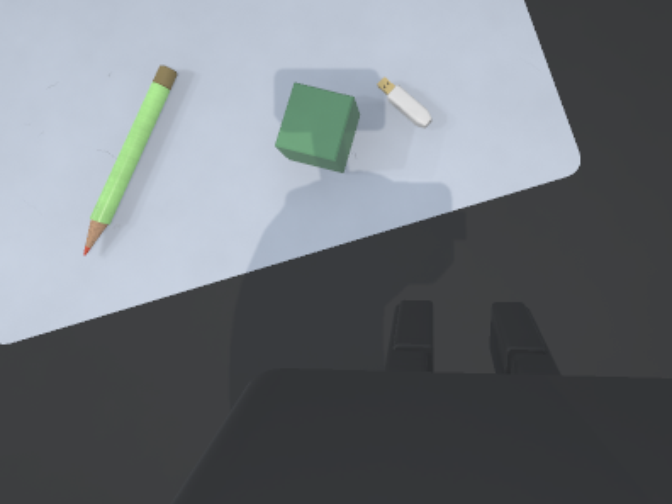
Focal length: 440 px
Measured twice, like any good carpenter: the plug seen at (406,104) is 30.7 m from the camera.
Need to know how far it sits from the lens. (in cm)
Roughly 30.7cm. The 30.7 m figure must have the wrong number or unit.
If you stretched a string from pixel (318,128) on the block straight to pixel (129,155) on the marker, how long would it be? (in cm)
Roughly 14.1cm.
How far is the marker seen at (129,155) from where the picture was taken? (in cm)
Roughly 34.2cm.
